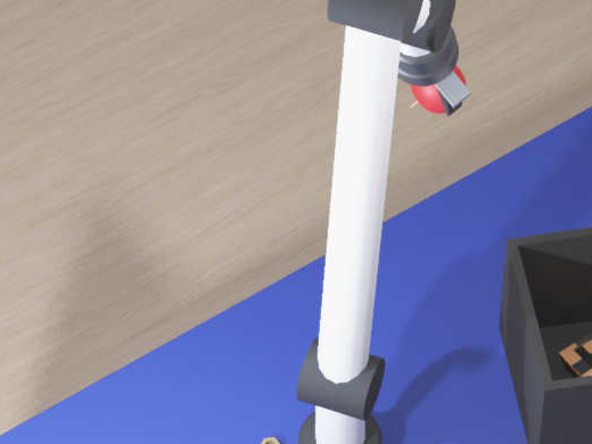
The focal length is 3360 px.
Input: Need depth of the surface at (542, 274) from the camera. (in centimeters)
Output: 369
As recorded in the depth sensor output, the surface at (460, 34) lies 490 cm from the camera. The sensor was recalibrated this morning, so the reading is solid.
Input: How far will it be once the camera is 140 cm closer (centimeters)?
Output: 350
